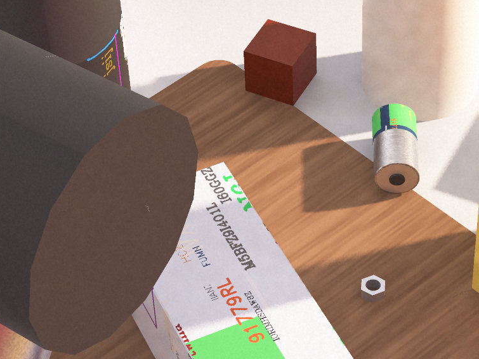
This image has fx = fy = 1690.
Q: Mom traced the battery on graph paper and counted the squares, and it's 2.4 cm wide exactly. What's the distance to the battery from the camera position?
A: 91 cm
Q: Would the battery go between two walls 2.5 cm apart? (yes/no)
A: yes
